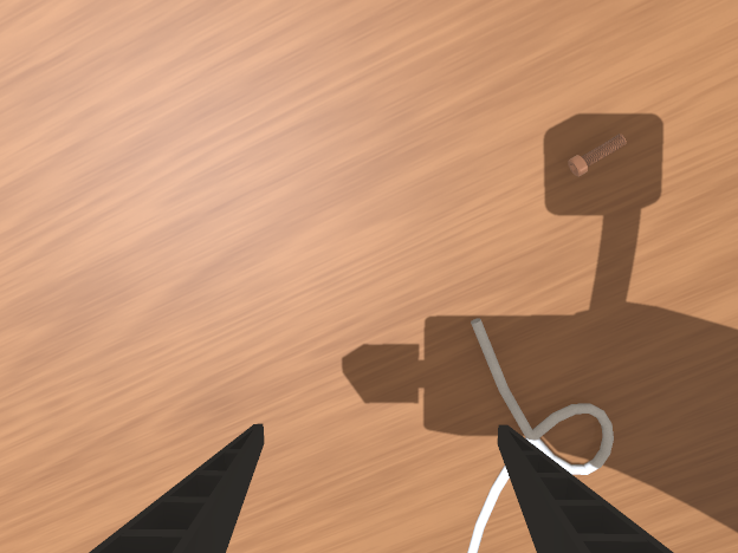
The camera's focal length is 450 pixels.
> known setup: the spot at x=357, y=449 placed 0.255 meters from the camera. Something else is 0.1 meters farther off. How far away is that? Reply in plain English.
It works out to 0.355 meters.
